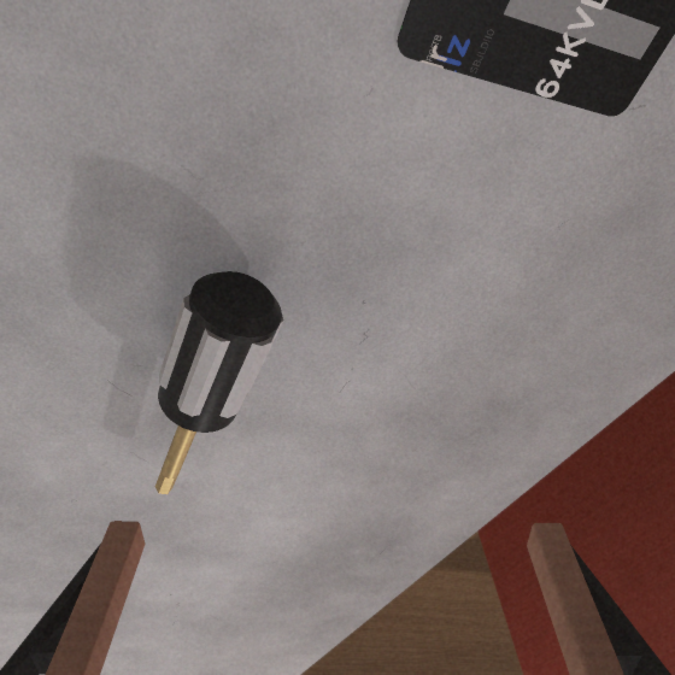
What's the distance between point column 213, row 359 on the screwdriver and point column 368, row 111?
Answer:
Estimated: 63mm.
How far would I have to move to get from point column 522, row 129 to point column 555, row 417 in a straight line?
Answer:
Around 115mm.
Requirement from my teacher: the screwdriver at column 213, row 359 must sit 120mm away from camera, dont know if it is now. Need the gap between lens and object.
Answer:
129mm.
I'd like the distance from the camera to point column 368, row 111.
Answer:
Depth: 118mm.
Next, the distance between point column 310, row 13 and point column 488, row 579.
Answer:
Somewhere around 2476mm.
